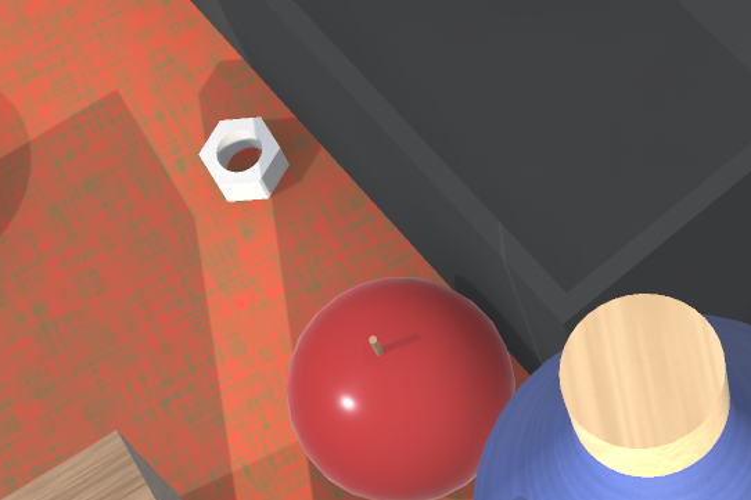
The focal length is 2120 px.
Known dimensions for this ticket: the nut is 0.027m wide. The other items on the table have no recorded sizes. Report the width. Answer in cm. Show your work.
Actual span = 2.7 cm (as stated)
There's nothing to calculate: the width is 2.7 cm.
